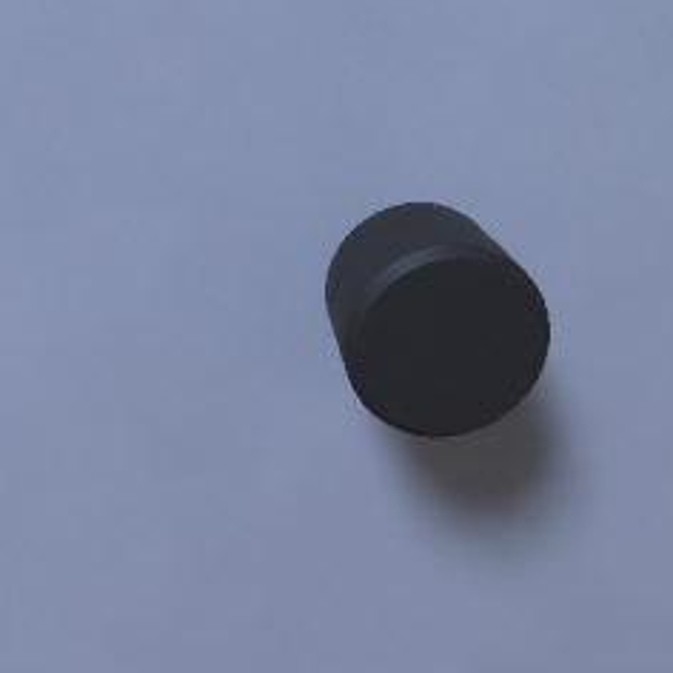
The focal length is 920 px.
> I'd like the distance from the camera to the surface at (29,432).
~12.5 cm
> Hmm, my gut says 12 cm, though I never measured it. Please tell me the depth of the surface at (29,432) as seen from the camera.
~12.5 cm
